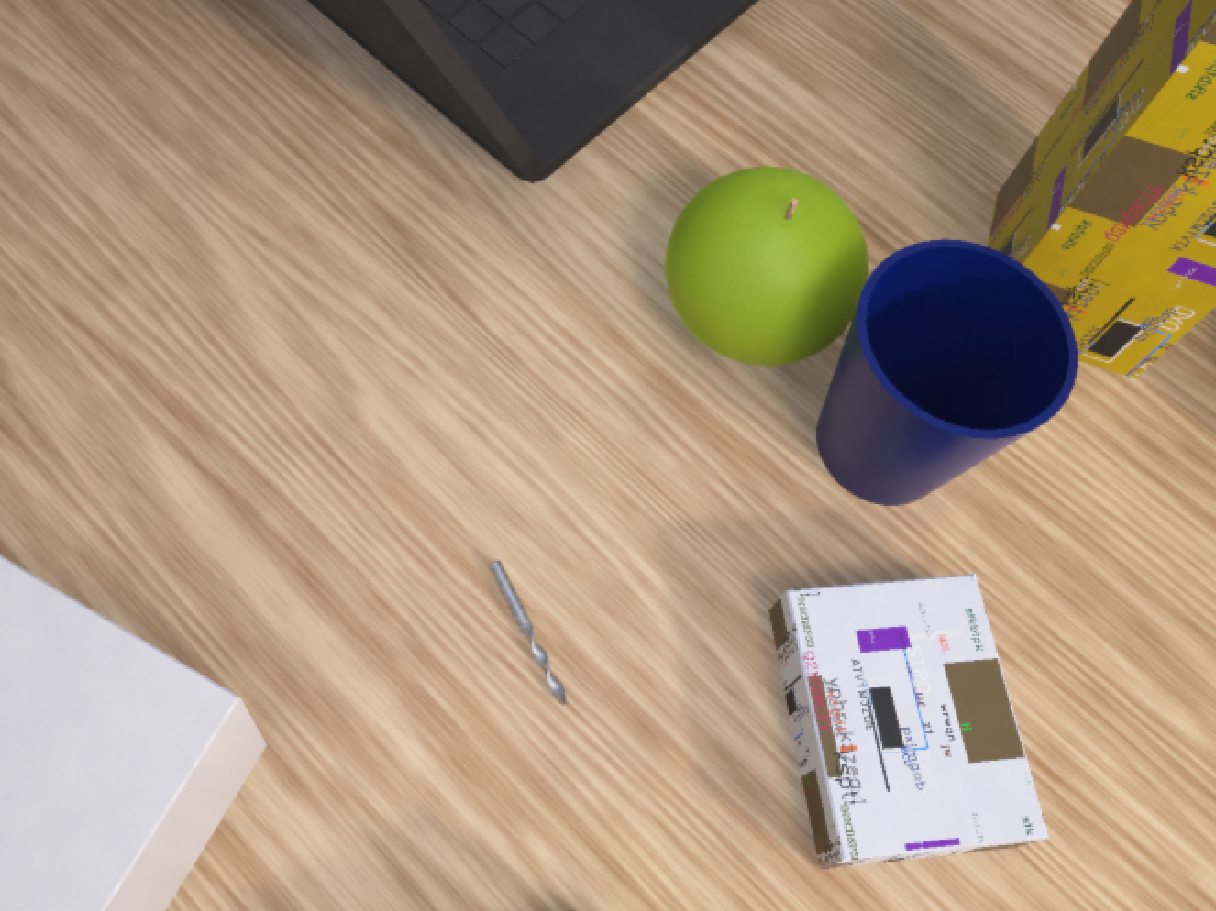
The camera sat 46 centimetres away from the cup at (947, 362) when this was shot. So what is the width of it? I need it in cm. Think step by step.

Depth = 46.0 cm (your figure)
Edges: (816, 431), (1048, 290)
Span in pixels = sqrt((1048 - 816)^2 + (431 - 290)^2) = 271 px
Focal length: about 1310 px
Physical span = depth * span in pixels / focal length = 46.0 * 271 / 1310 = 9.5 cm
